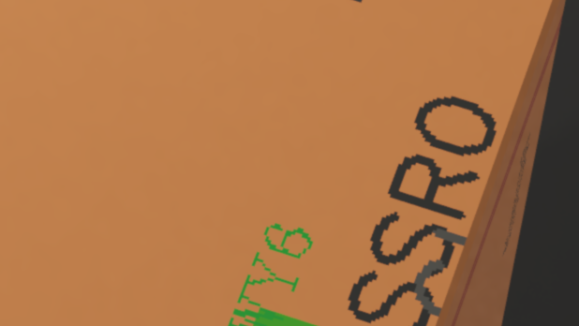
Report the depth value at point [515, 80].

370 mm.

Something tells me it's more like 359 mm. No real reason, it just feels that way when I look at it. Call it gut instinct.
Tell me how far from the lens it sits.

370 mm.

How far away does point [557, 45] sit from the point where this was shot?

581 mm.

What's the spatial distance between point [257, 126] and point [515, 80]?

31 mm.

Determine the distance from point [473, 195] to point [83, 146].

45 mm.

